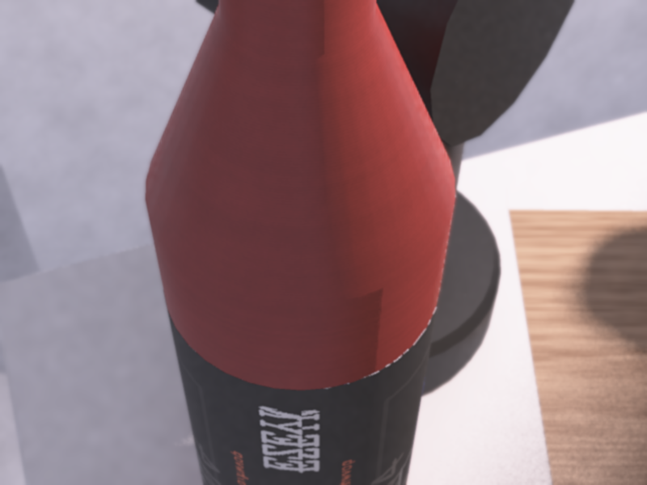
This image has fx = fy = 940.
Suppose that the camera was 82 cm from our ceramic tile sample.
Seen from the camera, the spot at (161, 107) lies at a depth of 84 cm.
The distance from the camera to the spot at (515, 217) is 47 cm.
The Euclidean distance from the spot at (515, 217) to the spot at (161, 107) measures 45 cm.
